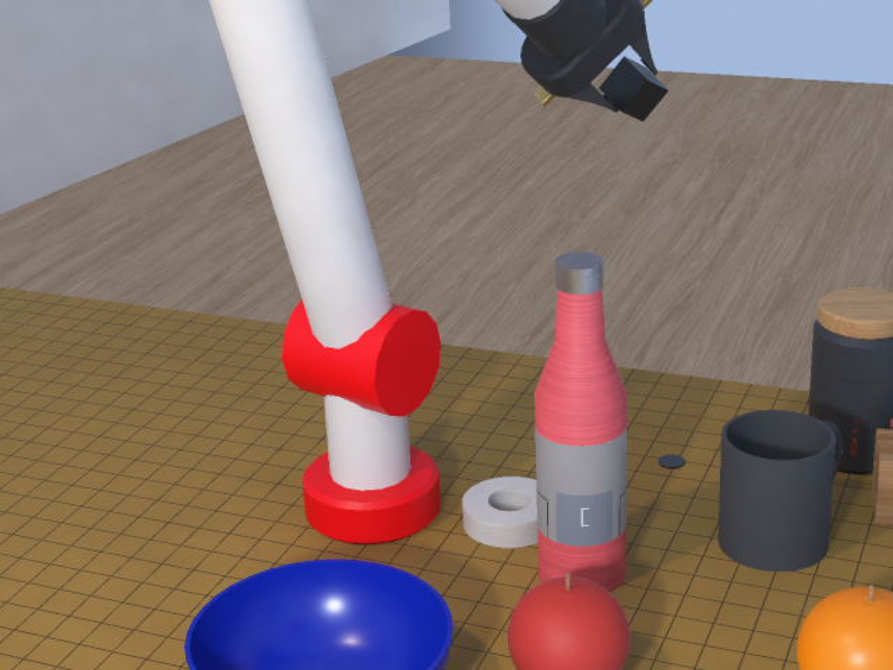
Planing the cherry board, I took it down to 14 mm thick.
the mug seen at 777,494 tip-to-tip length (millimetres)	114
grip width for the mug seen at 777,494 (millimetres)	73
